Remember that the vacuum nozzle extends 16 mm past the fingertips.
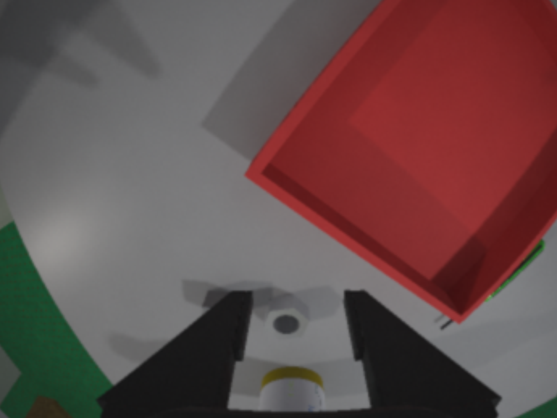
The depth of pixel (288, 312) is 229 mm.
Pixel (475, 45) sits 162 mm from the camera.
